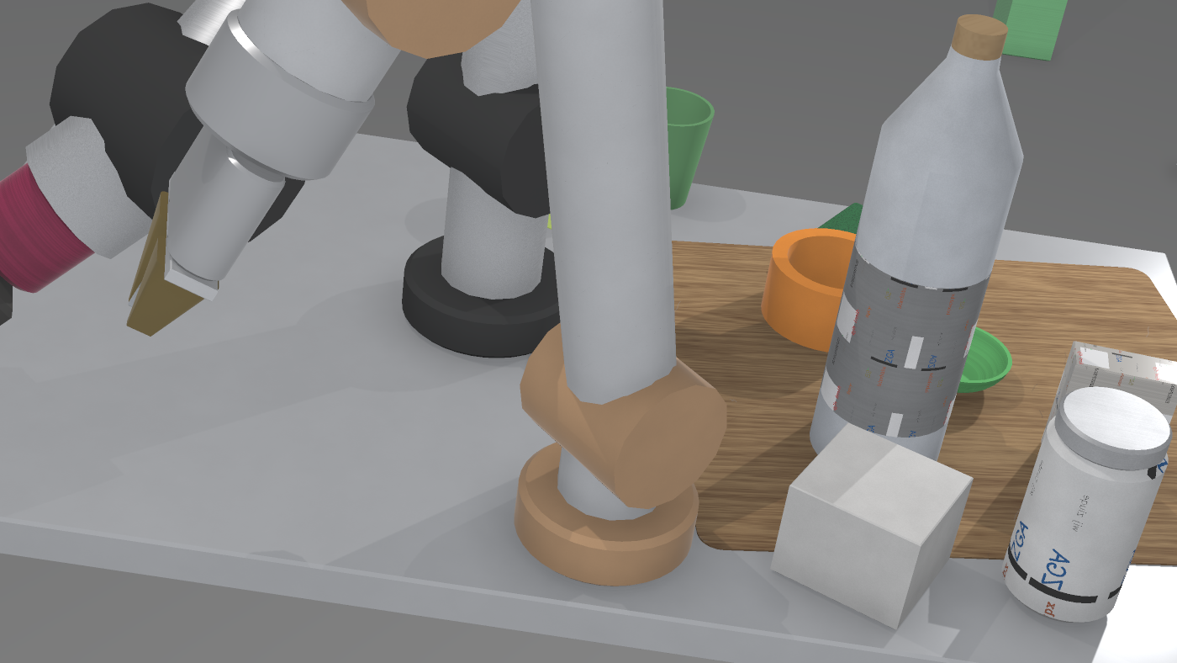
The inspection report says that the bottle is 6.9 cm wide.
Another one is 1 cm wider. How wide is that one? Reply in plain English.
Going by the figure you gave, it's 7.9 cm.
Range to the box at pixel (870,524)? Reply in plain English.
84.3 cm from the camera.
